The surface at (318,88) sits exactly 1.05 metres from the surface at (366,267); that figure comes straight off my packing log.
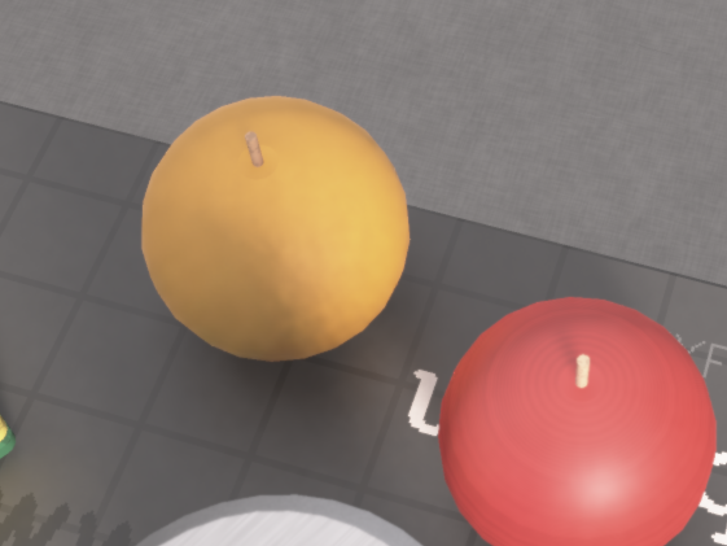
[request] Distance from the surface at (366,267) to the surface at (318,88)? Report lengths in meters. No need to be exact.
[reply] 1.05 metres
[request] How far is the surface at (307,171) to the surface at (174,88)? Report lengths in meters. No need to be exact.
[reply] 1.08 metres
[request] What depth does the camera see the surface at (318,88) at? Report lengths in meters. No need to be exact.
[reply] 1.37 metres
